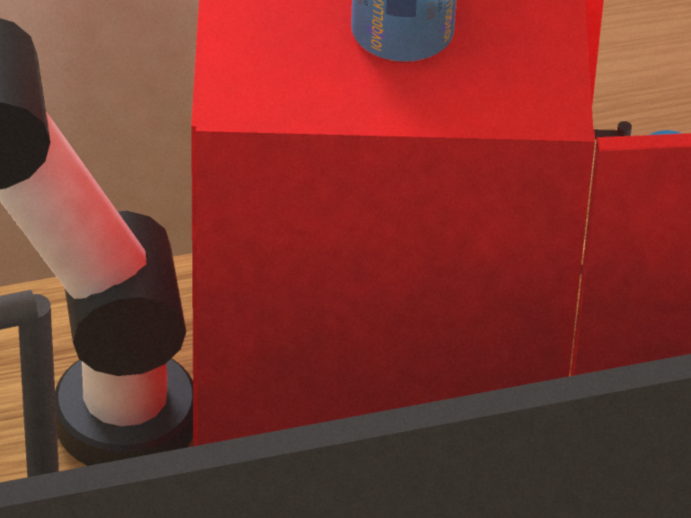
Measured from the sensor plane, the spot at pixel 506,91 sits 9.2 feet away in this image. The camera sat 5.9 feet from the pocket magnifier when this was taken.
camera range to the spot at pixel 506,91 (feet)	9.2
